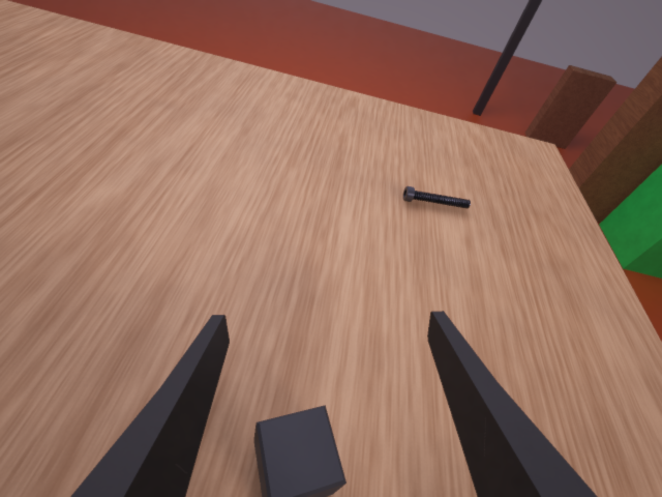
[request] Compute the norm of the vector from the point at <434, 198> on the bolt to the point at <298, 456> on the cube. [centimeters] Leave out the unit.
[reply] 22
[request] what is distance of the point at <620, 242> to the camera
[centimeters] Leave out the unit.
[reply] 188.1
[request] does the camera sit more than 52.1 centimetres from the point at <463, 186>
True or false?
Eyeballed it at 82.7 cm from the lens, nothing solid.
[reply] false
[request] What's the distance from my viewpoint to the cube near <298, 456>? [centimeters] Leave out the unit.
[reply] 13.4
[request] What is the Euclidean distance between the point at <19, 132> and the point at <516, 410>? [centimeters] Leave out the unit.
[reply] 34.7
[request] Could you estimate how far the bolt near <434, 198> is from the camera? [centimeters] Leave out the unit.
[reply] 29.2
